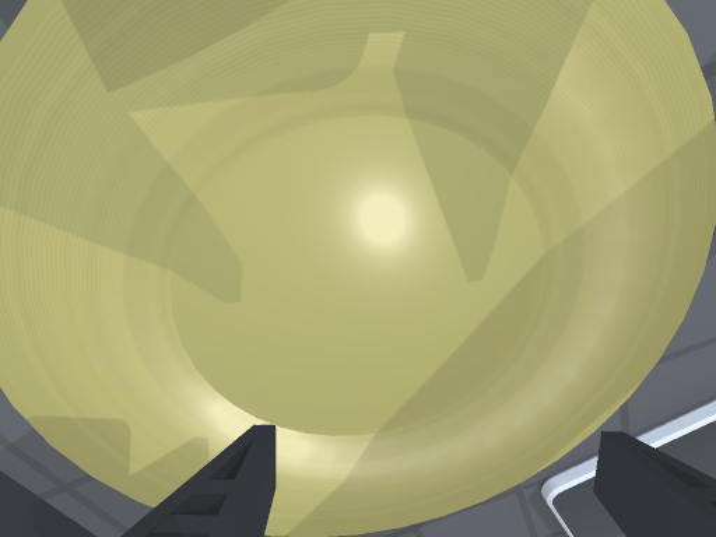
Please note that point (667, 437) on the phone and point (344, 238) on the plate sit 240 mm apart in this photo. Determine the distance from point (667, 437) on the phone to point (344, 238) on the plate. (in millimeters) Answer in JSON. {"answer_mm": 240}
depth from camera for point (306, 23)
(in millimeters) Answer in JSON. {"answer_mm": 112}
